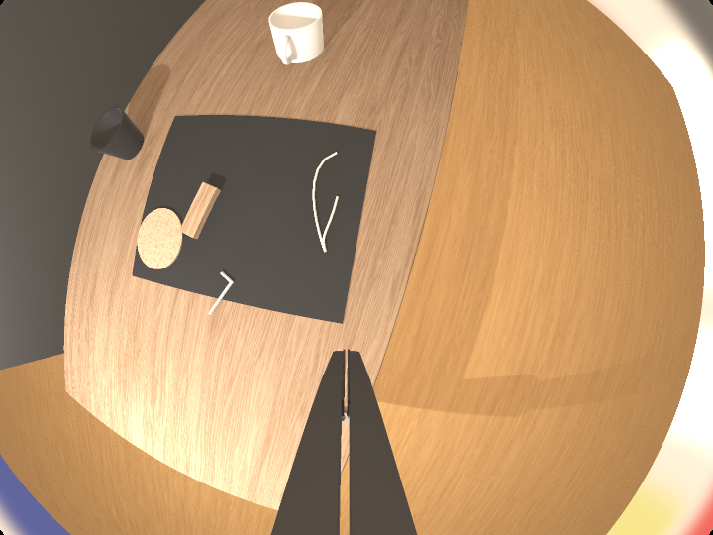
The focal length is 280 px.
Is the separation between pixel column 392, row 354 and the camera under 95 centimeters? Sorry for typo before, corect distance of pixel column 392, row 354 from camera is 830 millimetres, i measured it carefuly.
yes

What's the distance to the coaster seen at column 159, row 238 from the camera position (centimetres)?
27.1 centimeters

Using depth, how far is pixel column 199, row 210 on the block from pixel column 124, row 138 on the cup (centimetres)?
16 centimeters

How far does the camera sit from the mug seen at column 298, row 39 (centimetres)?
24.7 centimeters

